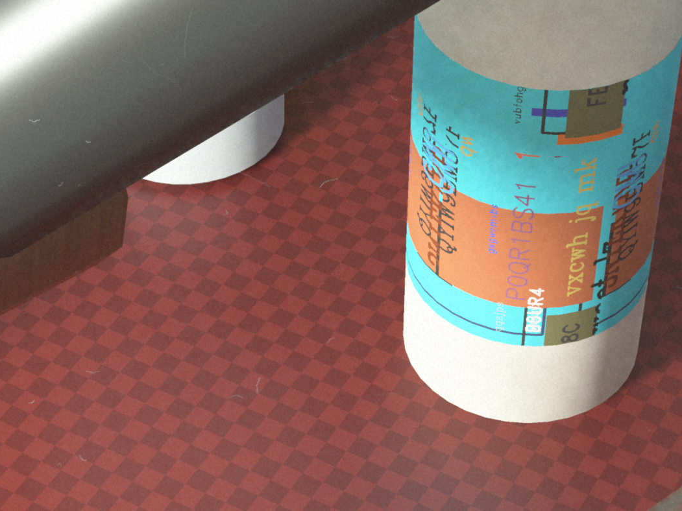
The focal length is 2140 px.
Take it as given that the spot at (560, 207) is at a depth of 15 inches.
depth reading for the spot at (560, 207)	15 inches
